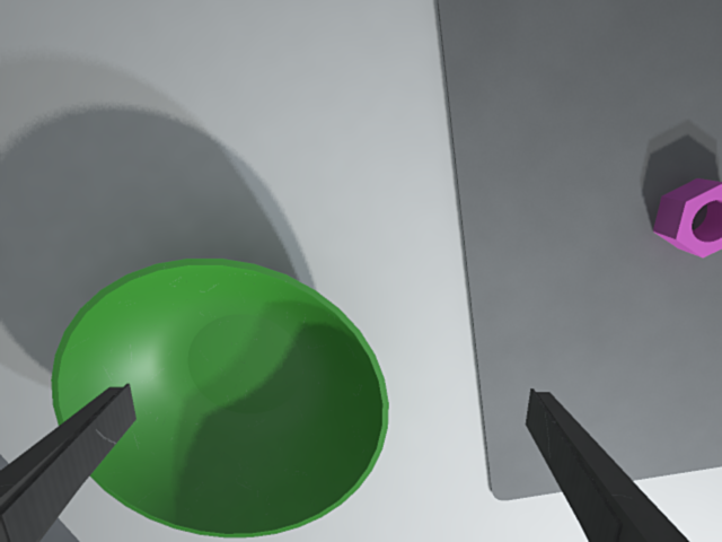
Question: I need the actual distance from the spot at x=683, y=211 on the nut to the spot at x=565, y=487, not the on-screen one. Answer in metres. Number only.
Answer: 0.174

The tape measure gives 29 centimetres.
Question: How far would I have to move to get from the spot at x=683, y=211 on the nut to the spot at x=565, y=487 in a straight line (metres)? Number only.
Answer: 0.29

